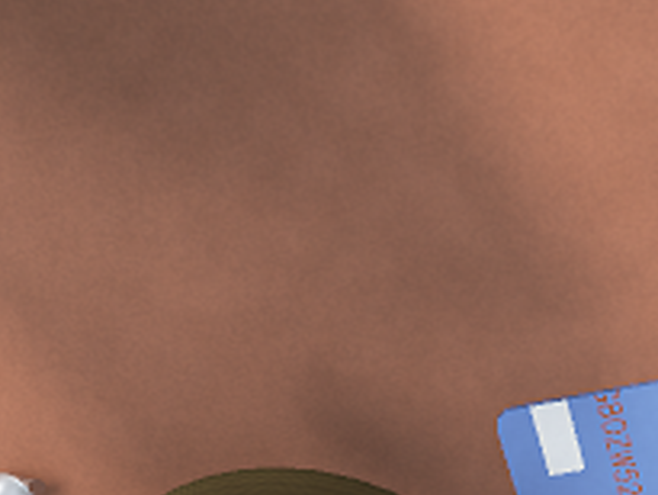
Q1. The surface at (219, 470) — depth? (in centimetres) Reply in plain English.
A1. 14.8 cm from the camera.

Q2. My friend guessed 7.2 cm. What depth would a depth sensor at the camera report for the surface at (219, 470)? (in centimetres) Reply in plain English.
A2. The depth is 14.8 cm.

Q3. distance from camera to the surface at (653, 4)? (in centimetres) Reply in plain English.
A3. Approximately 10.2 cm.

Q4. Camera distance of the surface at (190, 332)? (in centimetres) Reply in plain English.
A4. Roughly 13.6 cm from the viewpoint.

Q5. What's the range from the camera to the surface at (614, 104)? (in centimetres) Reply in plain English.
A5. Maybe 10.9 cm.

